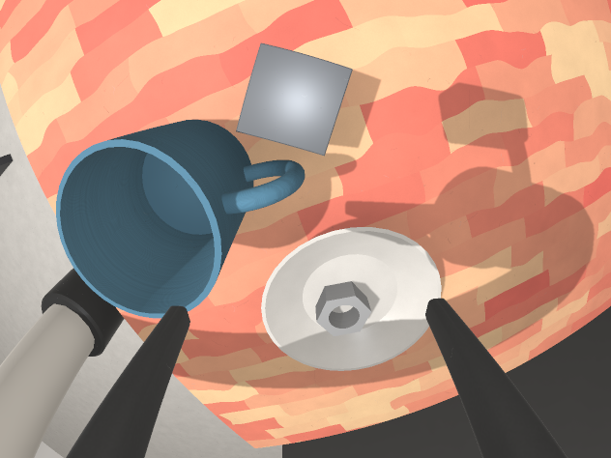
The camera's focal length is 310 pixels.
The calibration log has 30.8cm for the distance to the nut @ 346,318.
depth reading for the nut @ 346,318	30.8cm
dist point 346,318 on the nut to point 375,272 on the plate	5.7cm
